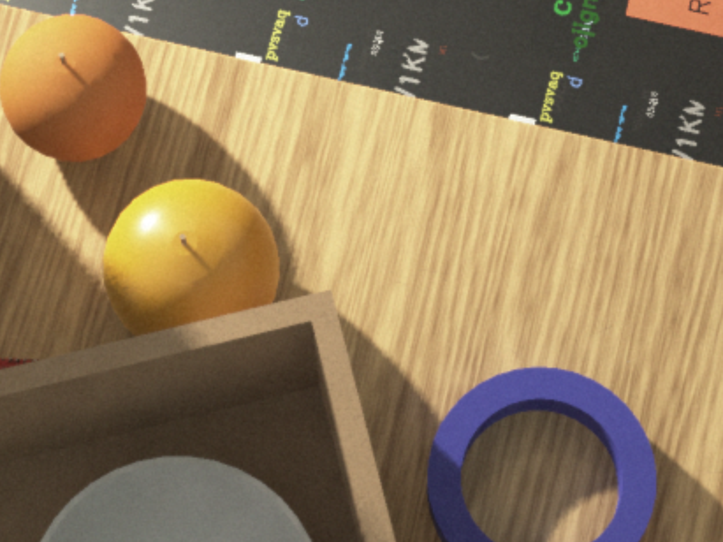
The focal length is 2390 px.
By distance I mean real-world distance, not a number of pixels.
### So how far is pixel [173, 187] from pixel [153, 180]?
Measured in 3D, the distance from pixel [173, 187] to pixel [153, 180] is 7.2 cm.

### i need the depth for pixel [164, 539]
Along the camera's viewing axis, pixel [164, 539] is 113 cm out.

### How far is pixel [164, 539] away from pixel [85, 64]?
Measured point to point, pixel [164, 539] and pixel [85, 64] are 22.9 cm apart.

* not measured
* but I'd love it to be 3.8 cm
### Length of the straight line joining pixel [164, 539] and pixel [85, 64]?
A straight line from pixel [164, 539] to pixel [85, 64] would be 22.9 cm long.

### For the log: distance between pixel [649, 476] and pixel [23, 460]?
From pixel [649, 476] to pixel [23, 460] it is 29.9 cm.

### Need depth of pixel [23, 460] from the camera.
The camera depth at pixel [23, 460] is 114.7 cm.

